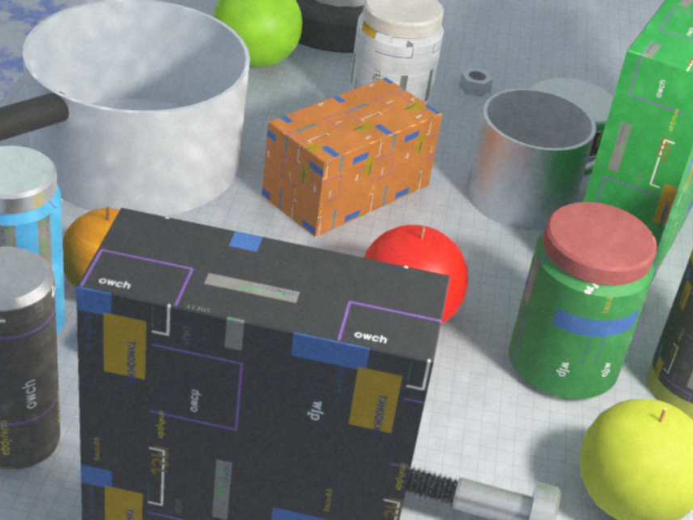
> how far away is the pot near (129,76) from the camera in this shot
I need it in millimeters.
1059 mm
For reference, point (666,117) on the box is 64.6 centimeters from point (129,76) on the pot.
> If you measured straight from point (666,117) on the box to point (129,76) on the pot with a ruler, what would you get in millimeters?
646 mm
